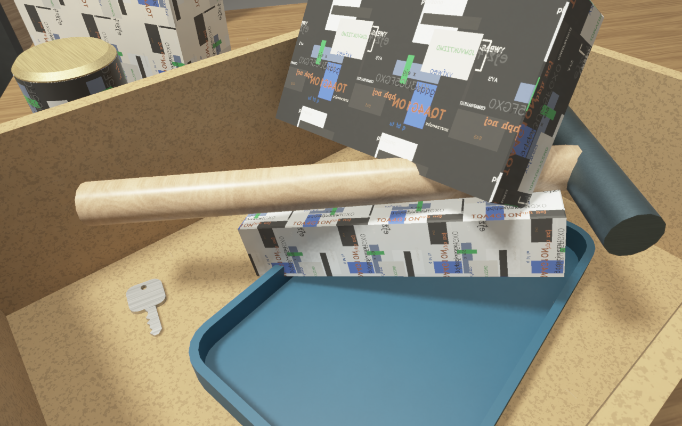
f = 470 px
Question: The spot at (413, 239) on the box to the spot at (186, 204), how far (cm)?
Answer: 12.6

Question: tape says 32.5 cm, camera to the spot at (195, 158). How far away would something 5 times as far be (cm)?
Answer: 162.5

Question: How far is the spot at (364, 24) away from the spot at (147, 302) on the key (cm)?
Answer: 21.8

